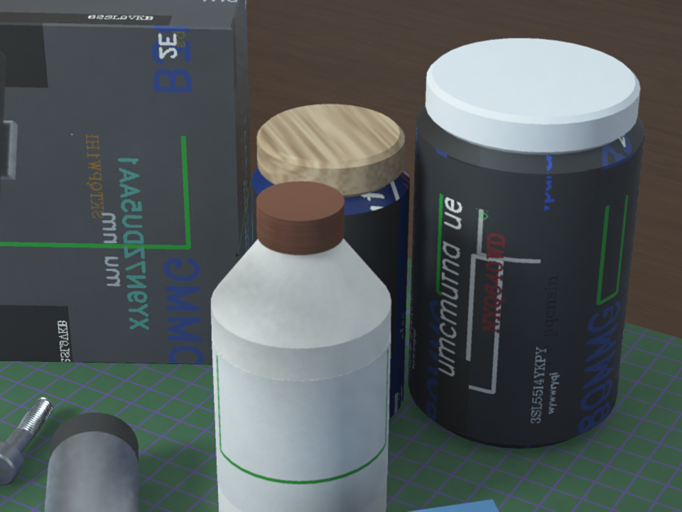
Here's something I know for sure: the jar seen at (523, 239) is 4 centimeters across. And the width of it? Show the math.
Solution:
True span = 4.0 cm (given)
There's nothing to calculate: the width is 4.0 cm.
